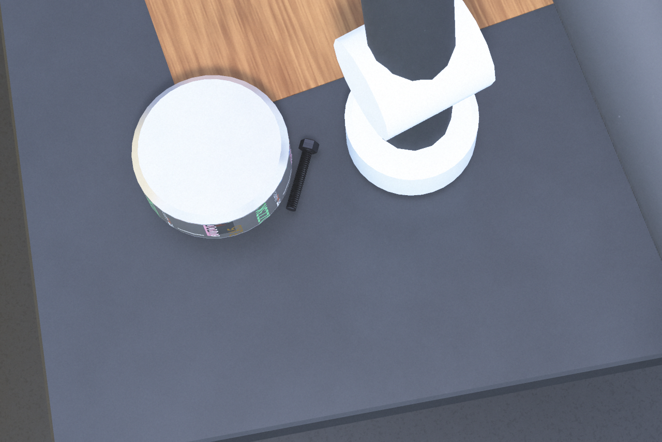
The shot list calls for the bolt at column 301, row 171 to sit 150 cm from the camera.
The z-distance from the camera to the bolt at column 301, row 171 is 79 cm.
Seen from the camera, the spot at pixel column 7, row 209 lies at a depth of 151 cm.
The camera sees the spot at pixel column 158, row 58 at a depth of 82 cm.
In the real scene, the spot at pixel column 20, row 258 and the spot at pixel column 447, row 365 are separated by 83 cm, point to point.
